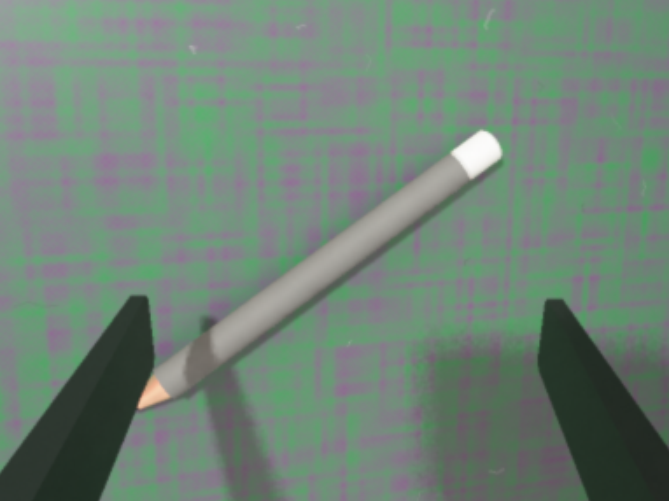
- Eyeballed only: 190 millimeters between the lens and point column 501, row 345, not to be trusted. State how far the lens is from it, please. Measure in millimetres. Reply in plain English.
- The range from the camera to point column 501, row 345 is 221 millimeters.
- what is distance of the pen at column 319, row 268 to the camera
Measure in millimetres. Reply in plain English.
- The distance between the lens and the pen at column 319, row 268 is 192 millimeters.
